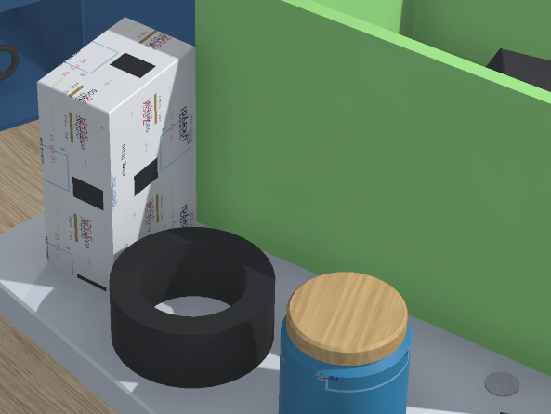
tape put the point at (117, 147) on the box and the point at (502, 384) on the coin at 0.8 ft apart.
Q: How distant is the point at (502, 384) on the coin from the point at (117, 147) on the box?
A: 0.8 ft
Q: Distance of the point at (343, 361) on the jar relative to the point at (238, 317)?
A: 0.3 ft
